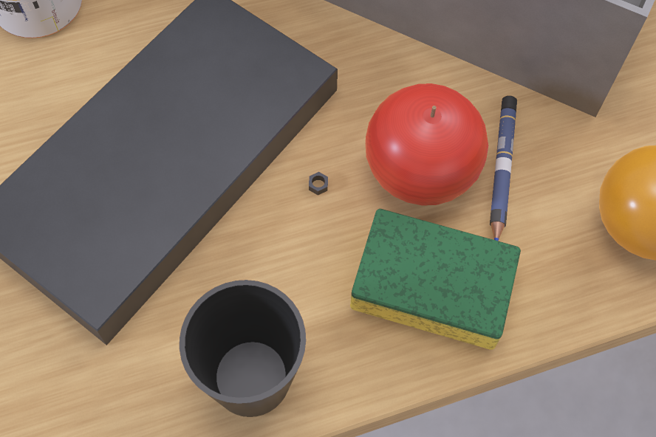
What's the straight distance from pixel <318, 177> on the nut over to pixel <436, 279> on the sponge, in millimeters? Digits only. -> 113
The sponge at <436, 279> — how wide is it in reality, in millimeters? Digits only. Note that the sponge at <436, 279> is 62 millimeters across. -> 62
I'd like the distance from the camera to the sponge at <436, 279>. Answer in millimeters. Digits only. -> 550
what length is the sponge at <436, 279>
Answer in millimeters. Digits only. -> 89
